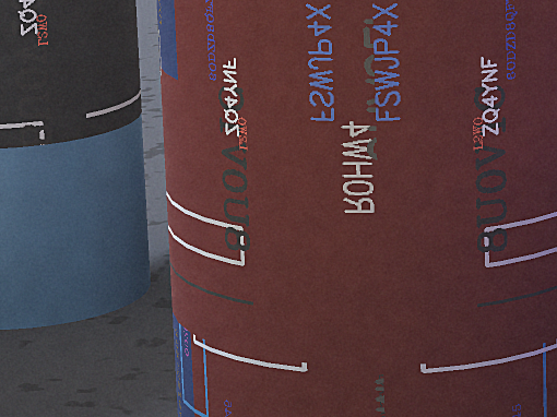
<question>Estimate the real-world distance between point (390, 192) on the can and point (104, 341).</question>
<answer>The distance is about 161 mm.</answer>
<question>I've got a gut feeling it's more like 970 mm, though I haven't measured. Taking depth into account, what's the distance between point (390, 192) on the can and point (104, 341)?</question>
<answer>Somewhere around 161 mm.</answer>
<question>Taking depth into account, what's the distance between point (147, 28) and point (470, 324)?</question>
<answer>Around 495 mm, point to point.</answer>
